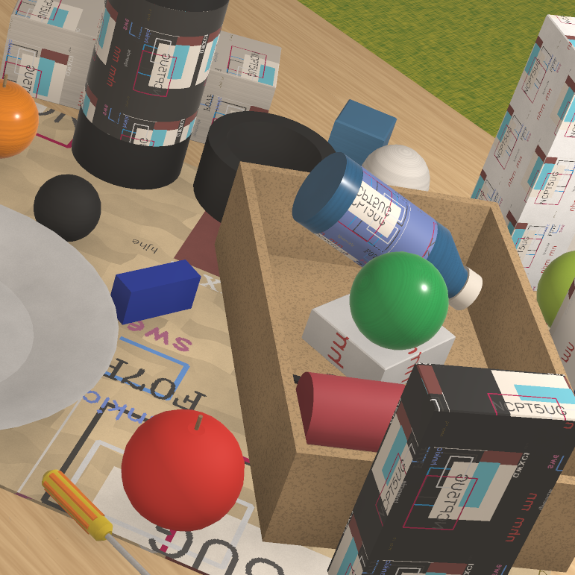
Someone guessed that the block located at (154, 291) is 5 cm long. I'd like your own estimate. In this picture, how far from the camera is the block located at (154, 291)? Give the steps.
Actual span ≈ 6.3 cm
Opposite edges: (113, 301), (199, 280)
Span in pixels = √((199 - 113)² + (301 - 280)²) = 89 px
Focal length ≈ 1610 px
Depth = focal length · actual span / span in pixels = 1610 · 6.3 / 89 = 114.0 cm
